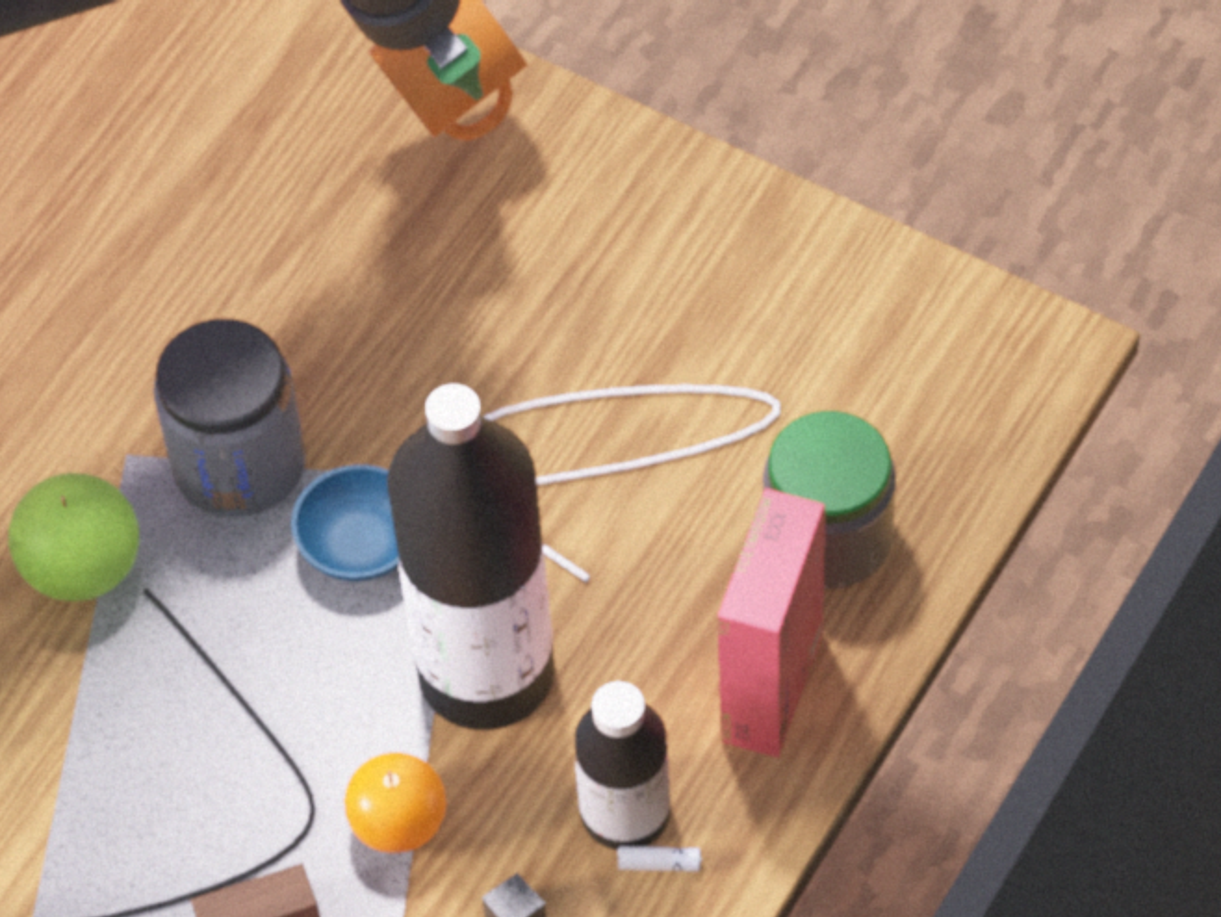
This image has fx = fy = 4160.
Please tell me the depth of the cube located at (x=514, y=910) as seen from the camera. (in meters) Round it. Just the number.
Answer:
2.5
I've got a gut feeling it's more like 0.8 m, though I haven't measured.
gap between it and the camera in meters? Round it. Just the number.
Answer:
2.5
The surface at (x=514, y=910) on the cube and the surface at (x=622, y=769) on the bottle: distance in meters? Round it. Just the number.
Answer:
0.1
